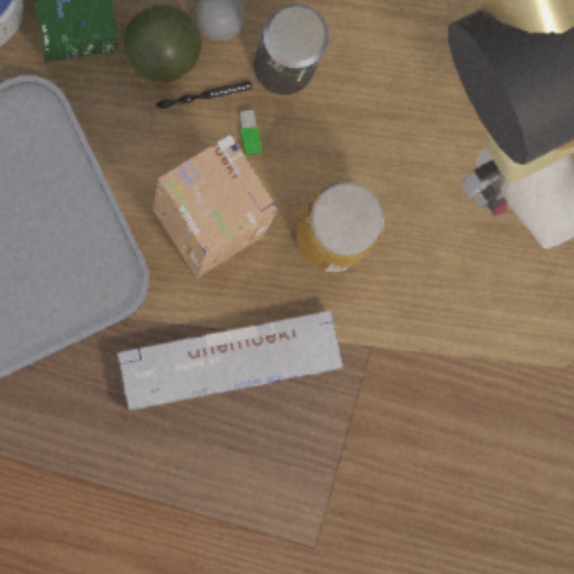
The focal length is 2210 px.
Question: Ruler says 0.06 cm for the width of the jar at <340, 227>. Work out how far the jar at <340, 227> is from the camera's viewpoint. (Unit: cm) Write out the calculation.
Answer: 0.06 cm can't be right, so I'll go by the picture.
Physical span ≈ 6.1 cm
Edge pixels: (312, 199), (365, 253)
Span in pixels = √((365 − 312)² + (253 − 199)²) = 76 px
Depth = focal length × physical span / span in pixels = 2210 × 6.1 / 76 = 177.4 cm
